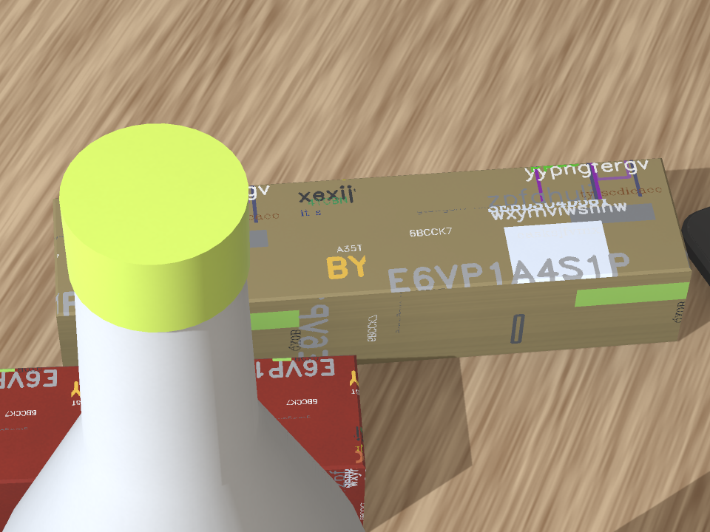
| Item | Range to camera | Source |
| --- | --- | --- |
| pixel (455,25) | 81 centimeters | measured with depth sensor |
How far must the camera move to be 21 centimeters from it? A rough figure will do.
60 centimeters
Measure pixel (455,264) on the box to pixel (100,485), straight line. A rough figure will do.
About 31 centimeters
